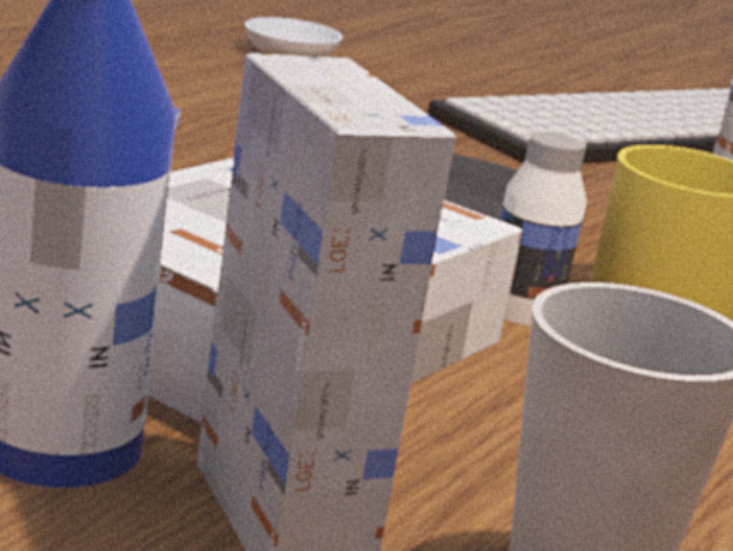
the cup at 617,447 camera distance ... 0.483 metres
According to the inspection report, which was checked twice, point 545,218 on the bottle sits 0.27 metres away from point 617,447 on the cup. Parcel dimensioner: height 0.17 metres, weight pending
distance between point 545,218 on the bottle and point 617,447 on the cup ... 0.27 metres
